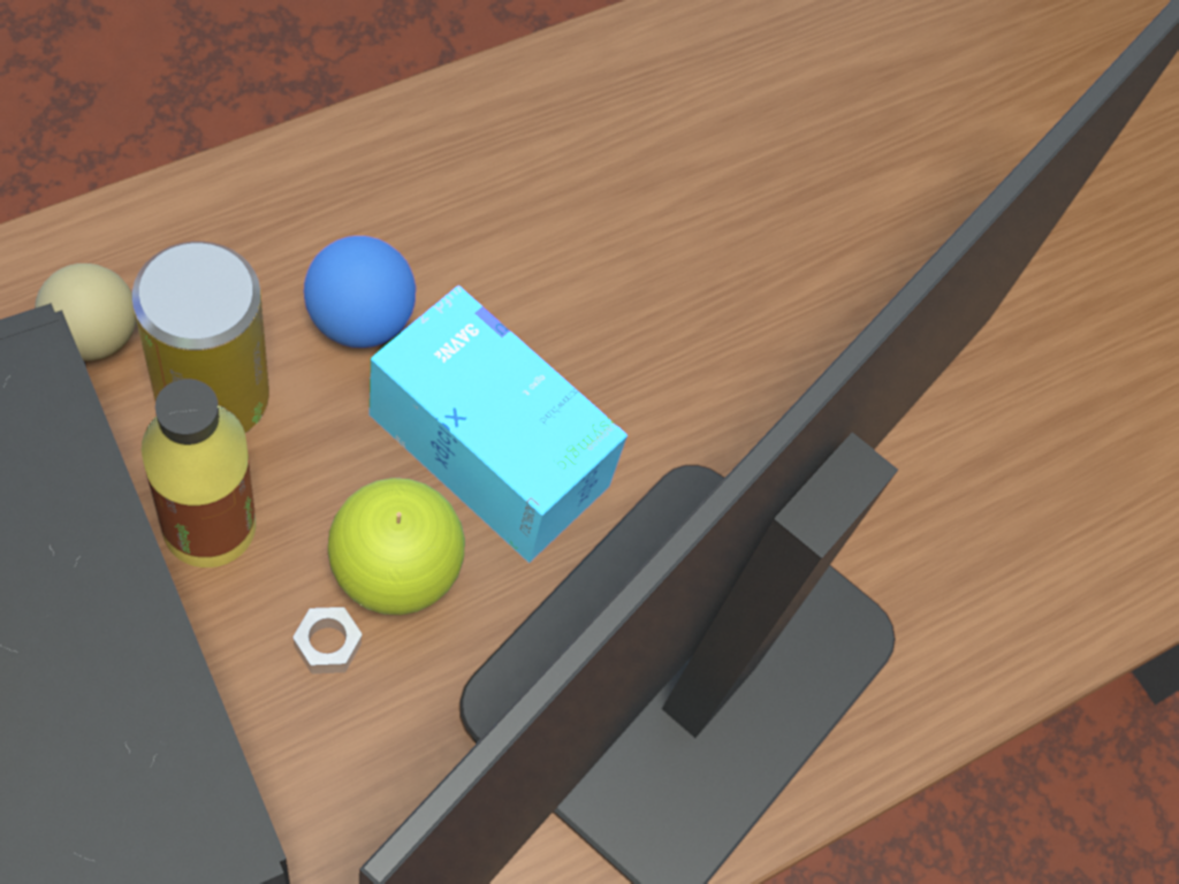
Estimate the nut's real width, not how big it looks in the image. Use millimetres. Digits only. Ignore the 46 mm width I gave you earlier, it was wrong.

36

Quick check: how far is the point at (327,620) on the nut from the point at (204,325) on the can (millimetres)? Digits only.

177

